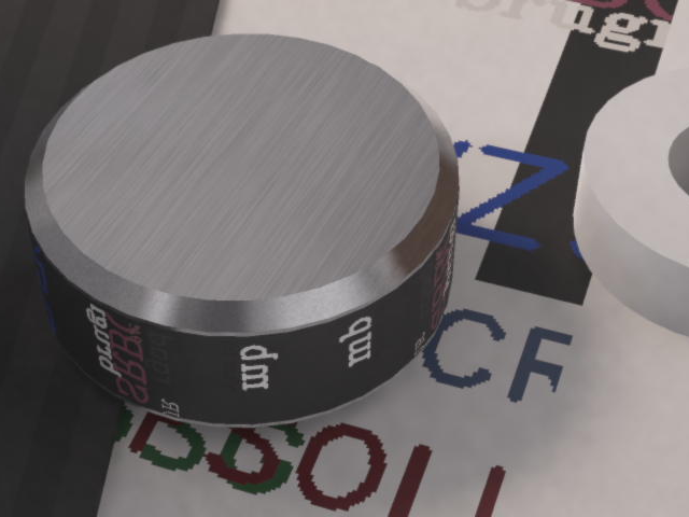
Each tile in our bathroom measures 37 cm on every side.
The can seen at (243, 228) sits 29 cm from the camera.
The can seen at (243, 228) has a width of 8 cm.
